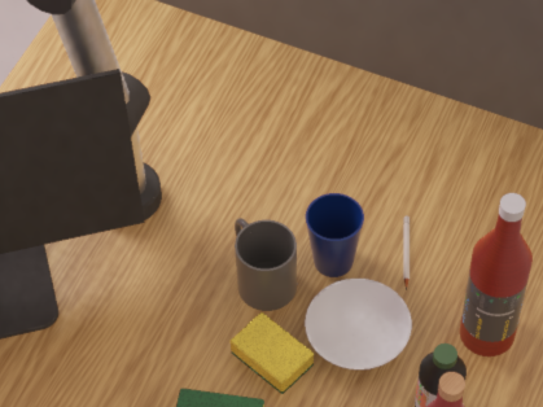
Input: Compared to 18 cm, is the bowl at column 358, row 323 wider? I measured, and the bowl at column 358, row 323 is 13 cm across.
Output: no
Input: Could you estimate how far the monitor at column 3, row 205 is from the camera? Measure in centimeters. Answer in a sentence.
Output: That's 180 cm.
